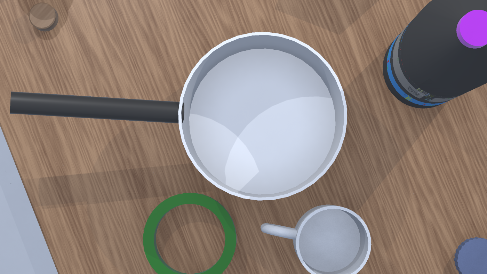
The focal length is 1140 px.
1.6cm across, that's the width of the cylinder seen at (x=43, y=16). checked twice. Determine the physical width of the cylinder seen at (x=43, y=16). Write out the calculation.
Physical span = 1.6 cm, as given
There's nothing to calculate: the width is 1.6 cm.
